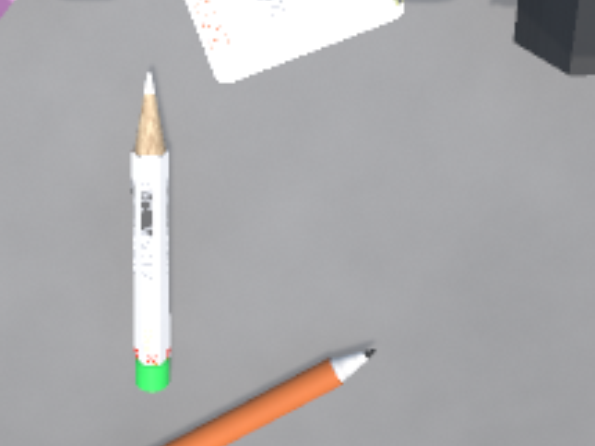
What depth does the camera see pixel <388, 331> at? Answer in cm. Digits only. 27.9
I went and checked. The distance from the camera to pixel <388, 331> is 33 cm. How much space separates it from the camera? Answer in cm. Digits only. 33
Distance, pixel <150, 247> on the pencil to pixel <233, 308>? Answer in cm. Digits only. 4.3
